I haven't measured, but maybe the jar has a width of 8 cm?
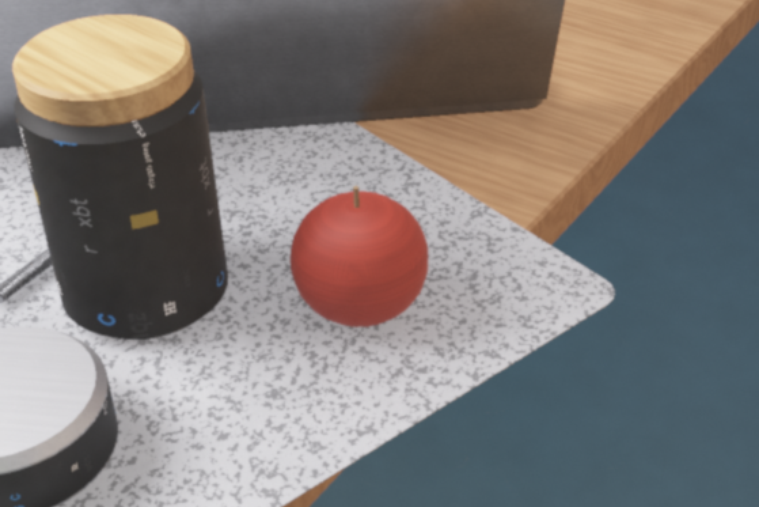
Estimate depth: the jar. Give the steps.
True size: about 7.5 cm
Edge pixels: (34, 190), (212, 164)
Size in the image = sqrt((212 - 34)^2 + (190 - 164)^2) = 180 px
Focal length: about 1260 px
Distance from the camera = focal length * true size / size in the image = 1260 * 7.5 / 180 = 52.5 cm
